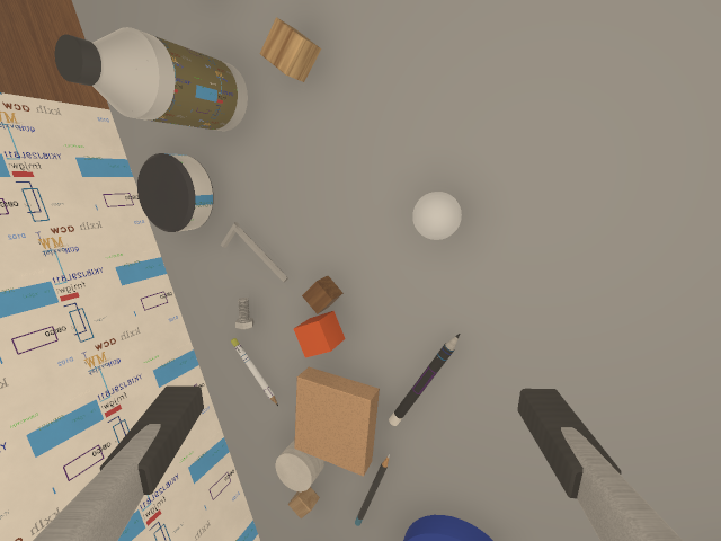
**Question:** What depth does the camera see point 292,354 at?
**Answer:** Estimated at 0.44 meters.

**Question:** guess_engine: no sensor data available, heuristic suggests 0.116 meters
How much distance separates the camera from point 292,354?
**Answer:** The camera is 0.44 meters from point 292,354.

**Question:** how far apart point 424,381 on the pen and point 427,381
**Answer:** 0.003 meters

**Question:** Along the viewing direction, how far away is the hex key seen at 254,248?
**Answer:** I'd estimate 0.42 meters.

